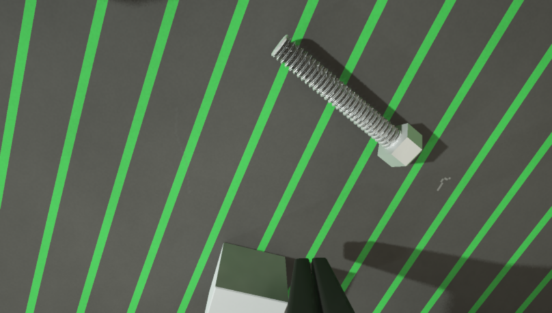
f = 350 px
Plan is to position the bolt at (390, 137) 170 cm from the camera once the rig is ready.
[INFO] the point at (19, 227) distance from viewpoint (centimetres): 13.2
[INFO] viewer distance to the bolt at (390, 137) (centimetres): 11.3
